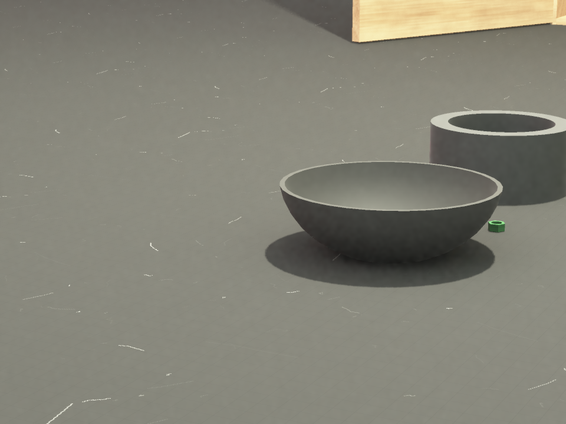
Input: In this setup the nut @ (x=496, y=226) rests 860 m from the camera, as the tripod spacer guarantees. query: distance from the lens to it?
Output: Roughly 860 mm. The 860 m figure must have the wrong number or unit.
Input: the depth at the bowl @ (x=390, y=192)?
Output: 869 mm.
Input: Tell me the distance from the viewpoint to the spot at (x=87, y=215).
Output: 900 mm.
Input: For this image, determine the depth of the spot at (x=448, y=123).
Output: 964 mm.
